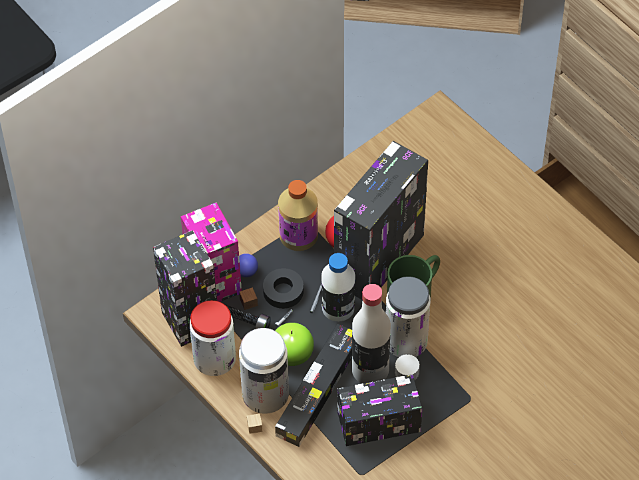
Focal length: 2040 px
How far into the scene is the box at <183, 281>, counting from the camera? The box at <183, 281> sits about 3.19m away.
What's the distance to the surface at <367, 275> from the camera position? 3.31m or so.
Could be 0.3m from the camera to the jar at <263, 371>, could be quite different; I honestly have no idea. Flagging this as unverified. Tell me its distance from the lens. I'd estimate 3.15m.
